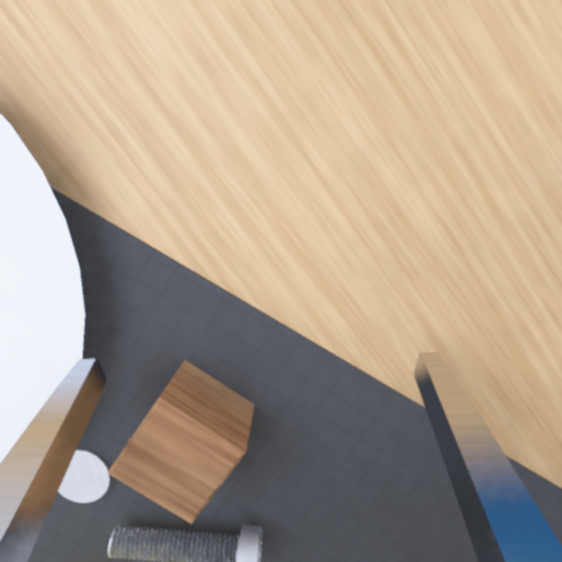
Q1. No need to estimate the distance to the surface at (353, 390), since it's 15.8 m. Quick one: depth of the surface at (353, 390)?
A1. I think there's been a mix-up: it looks like 15.8 cm, not 15.8 m.

